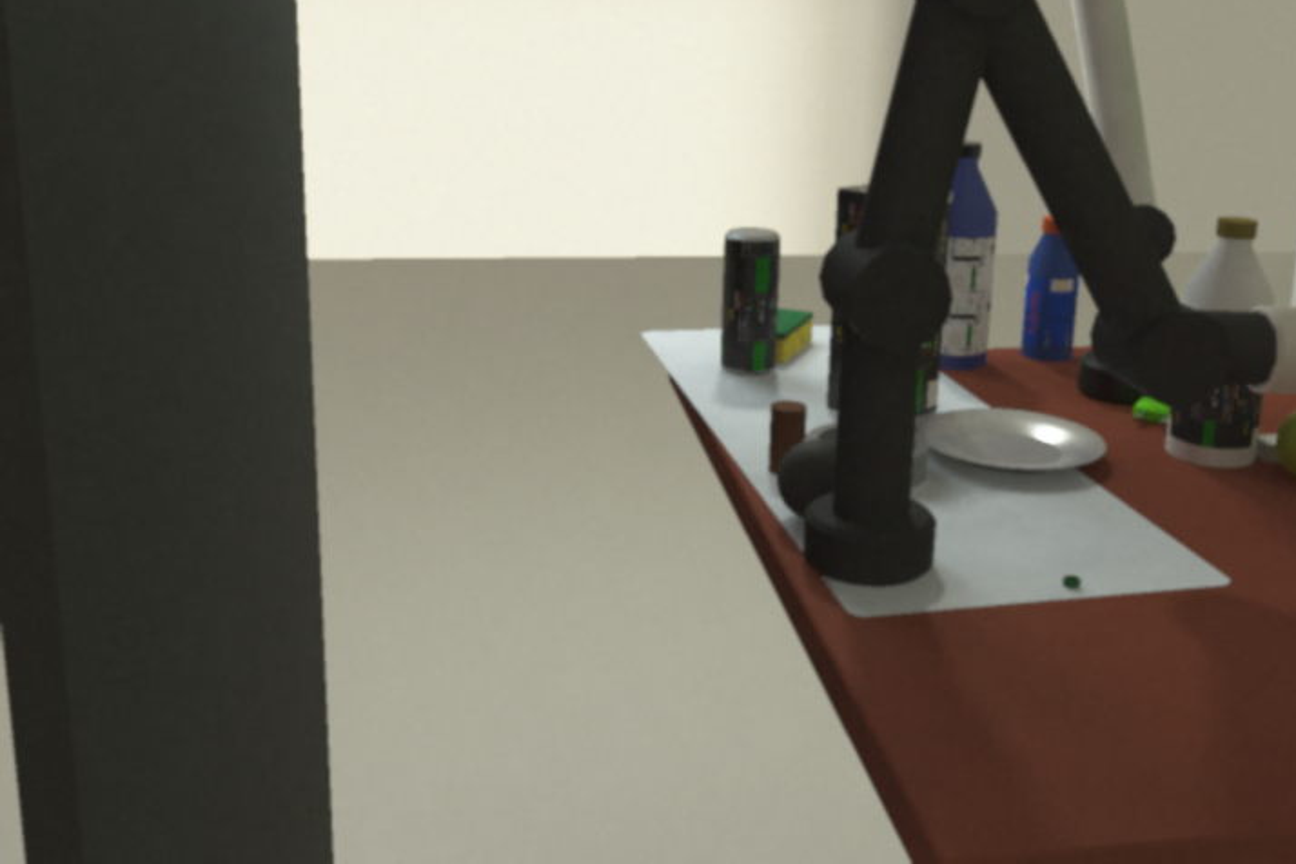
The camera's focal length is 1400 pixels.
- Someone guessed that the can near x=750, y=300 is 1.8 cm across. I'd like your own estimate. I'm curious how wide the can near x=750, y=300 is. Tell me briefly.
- Around 5.1 cm, I'd say.
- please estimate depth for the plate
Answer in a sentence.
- It's about 114.6 cm away.
